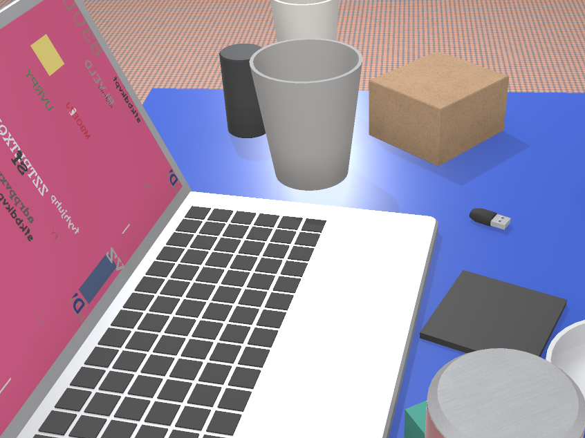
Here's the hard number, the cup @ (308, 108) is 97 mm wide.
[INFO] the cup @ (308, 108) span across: 97 mm
